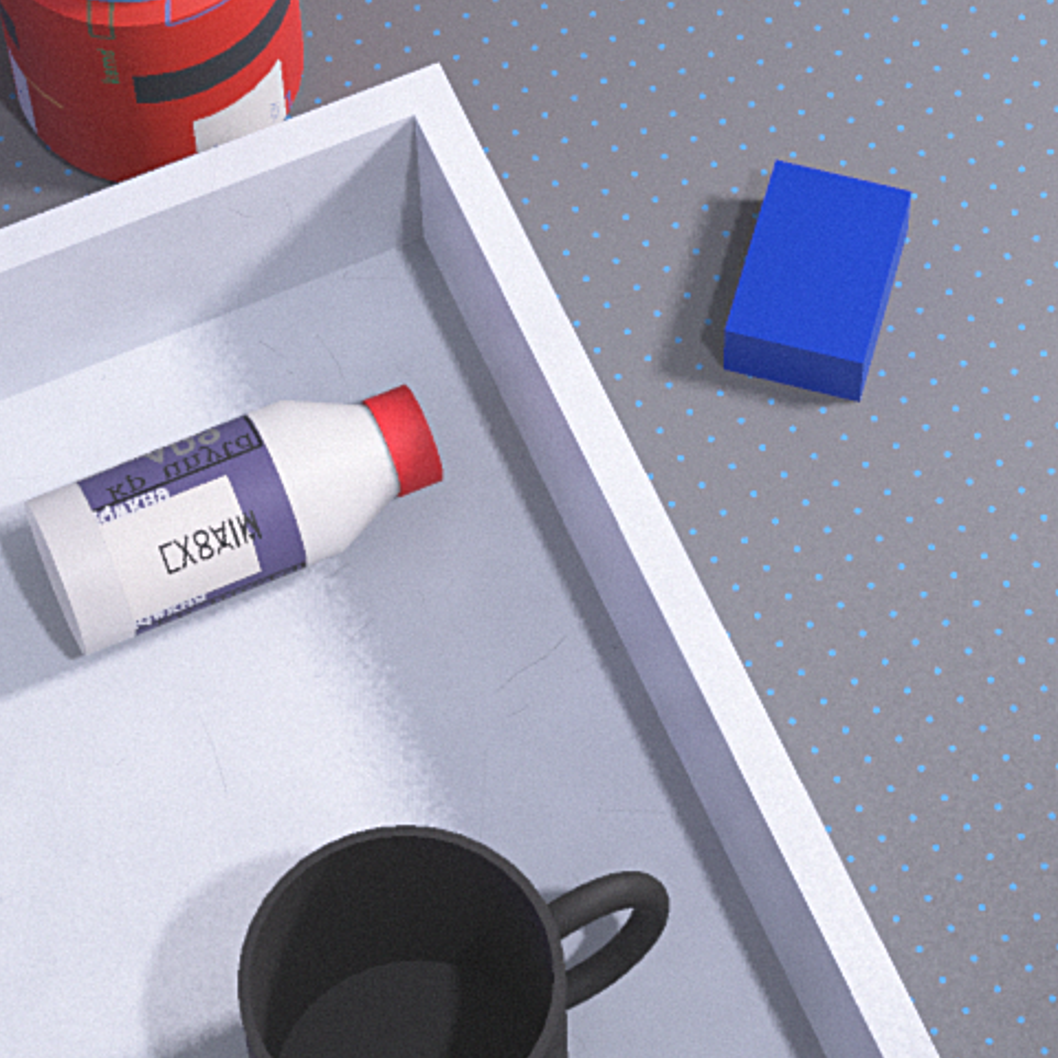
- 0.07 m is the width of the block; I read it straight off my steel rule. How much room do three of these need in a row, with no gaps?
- 0.21 m
